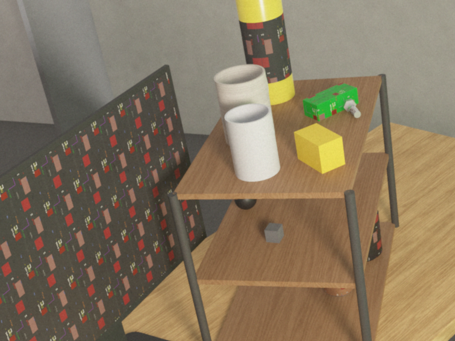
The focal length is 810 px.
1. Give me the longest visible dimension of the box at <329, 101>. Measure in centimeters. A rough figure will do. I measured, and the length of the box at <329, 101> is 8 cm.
8 cm.
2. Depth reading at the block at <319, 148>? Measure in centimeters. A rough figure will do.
97 cm.
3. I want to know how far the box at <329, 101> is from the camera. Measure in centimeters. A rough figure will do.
111 cm.
